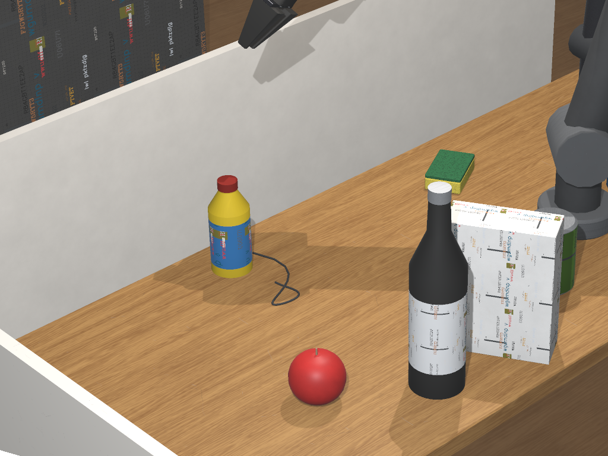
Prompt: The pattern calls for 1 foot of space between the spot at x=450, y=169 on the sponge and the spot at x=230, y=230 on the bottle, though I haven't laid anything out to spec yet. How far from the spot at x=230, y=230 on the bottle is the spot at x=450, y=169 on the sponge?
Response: Roughly 1.4 feet.

